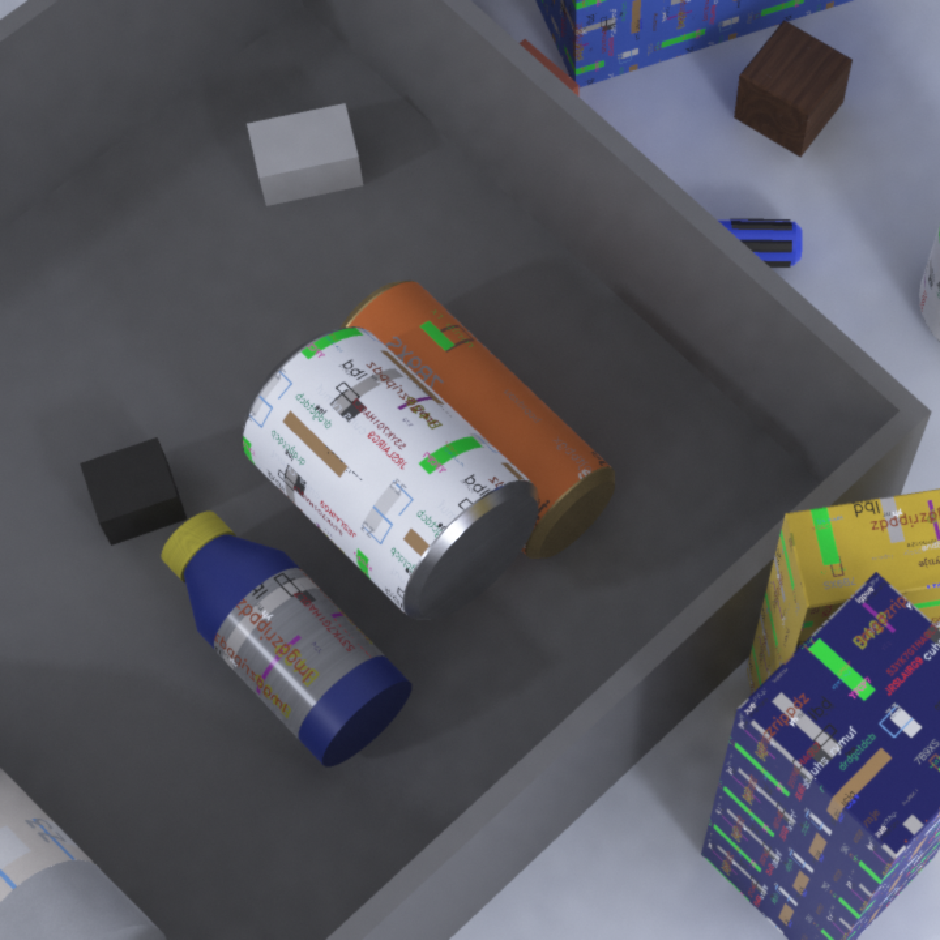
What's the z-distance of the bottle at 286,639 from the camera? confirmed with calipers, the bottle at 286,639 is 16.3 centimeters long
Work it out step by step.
Actual span = 16.3 cm, as given
Edge pixels: (179, 528), (378, 735)
Apparent span = √((378 - 179)² + (735 - 528)²) = 287 px
Focal length ≈ 2100 px
Distance from the camera = focal length × actual span / apparent span = 2100 × 16.3 / 287 = 119.3 cm
